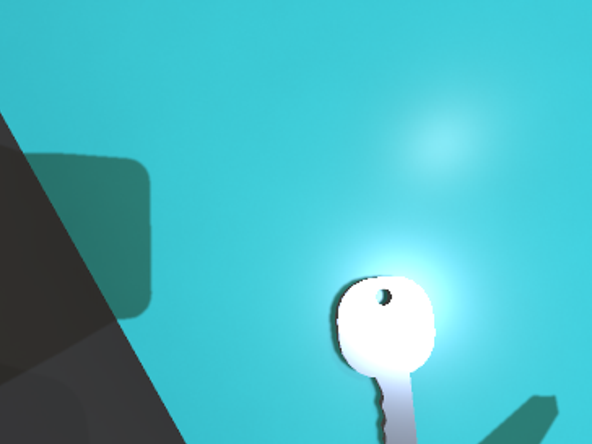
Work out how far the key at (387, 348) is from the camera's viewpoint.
9.1 cm
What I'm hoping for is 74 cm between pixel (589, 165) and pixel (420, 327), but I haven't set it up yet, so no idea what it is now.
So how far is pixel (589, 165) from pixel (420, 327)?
6.4 cm
